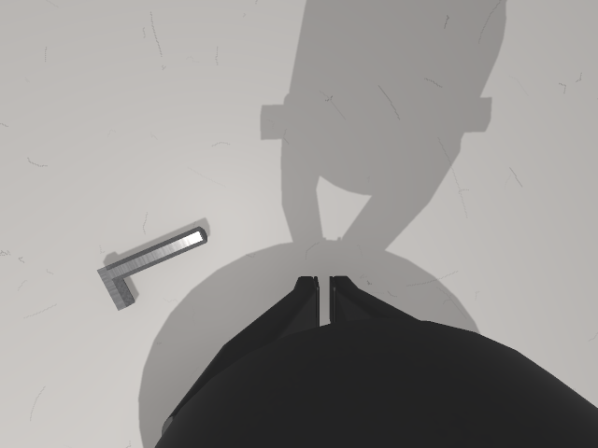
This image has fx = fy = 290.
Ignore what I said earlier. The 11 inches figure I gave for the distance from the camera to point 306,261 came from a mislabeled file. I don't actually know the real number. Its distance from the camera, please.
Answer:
about 5.5 inches
